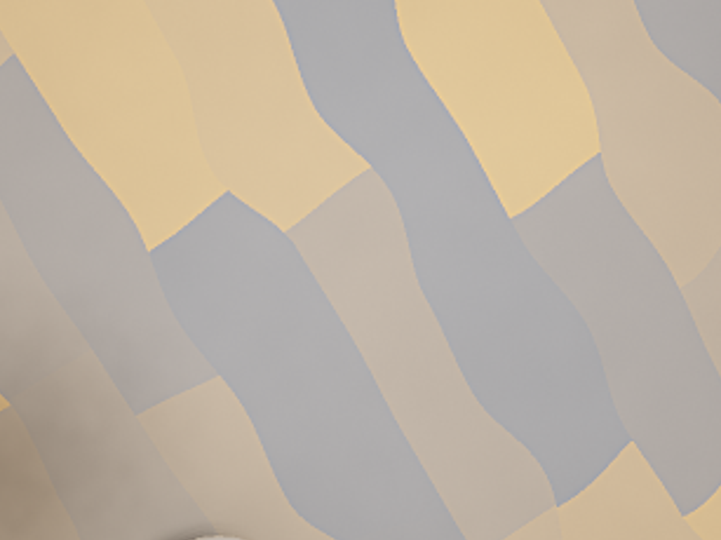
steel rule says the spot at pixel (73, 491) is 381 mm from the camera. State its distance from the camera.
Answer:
381 mm.
